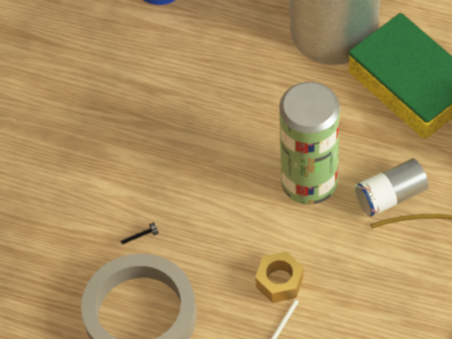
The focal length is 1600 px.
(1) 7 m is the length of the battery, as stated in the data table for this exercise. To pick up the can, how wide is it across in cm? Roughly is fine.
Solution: Approximately 5 centimeters.
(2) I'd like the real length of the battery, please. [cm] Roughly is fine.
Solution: Roughly 7 centimeters. The 7 m figure must have the wrong number or unit.
